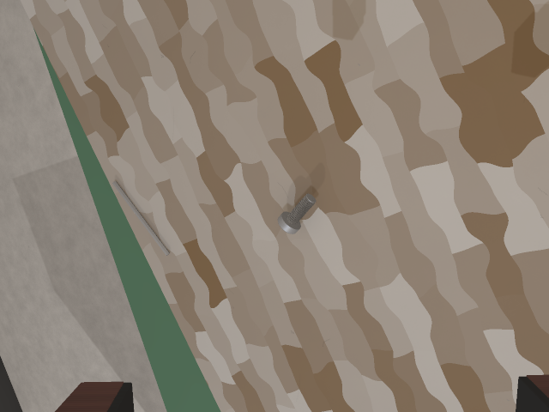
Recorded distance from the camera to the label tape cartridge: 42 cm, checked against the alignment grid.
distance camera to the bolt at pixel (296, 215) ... 28.4 cm.
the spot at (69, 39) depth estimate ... 34.4 cm.
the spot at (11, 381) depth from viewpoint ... 207.3 cm.
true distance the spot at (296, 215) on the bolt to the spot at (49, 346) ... 191.7 cm.
